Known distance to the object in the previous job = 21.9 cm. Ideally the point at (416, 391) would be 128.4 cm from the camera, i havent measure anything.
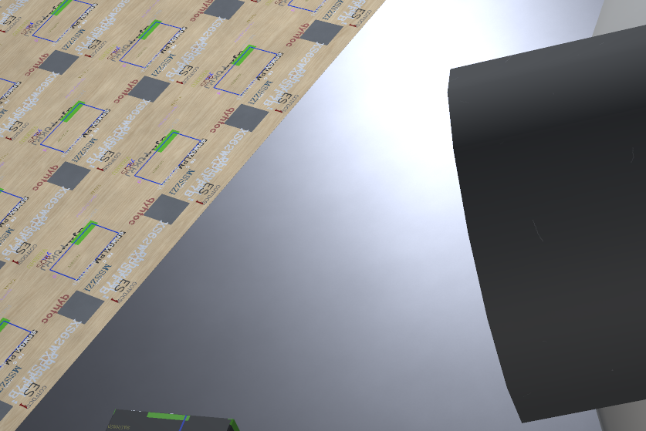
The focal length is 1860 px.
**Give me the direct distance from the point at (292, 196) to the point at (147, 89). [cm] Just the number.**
149.6

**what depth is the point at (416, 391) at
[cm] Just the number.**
117.7

